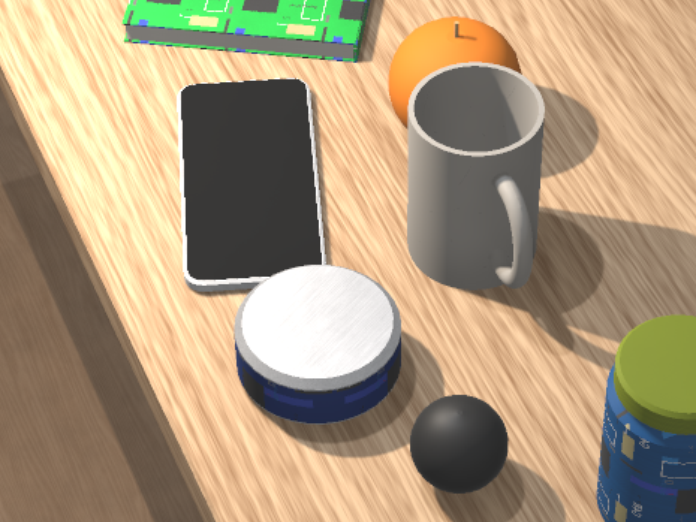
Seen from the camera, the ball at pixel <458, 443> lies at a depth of 46 inches.
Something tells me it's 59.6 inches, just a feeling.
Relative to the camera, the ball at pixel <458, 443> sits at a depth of 46 inches.
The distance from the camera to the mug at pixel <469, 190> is 48.8 inches.
